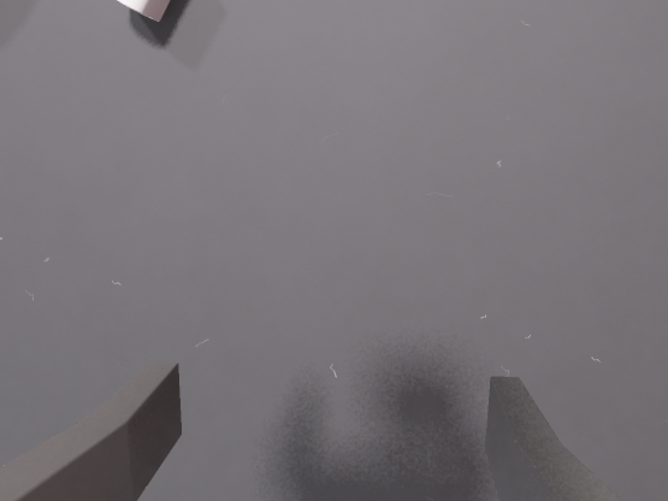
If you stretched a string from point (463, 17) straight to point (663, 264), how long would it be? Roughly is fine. About 18cm, straight-line.
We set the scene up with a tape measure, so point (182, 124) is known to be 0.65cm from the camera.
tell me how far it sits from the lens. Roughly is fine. 0.65cm can't be right. It looks like about 30cm.
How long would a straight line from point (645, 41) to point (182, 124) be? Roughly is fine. Straight line: 25cm.
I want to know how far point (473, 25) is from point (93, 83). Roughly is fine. Roughly 21cm.
